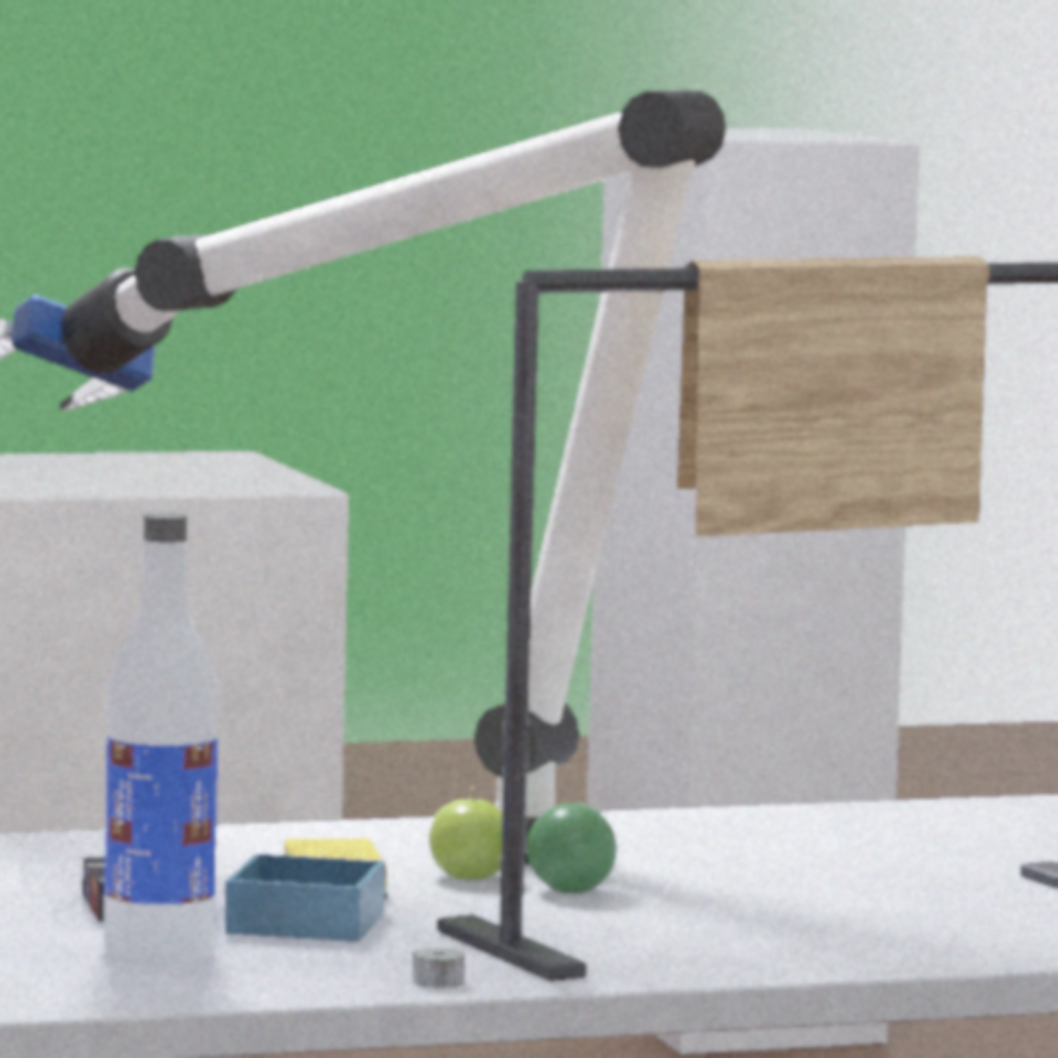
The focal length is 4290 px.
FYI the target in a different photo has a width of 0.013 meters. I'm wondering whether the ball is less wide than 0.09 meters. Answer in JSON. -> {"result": true}
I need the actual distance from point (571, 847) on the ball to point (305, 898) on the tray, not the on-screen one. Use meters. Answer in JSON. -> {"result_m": 0.23}
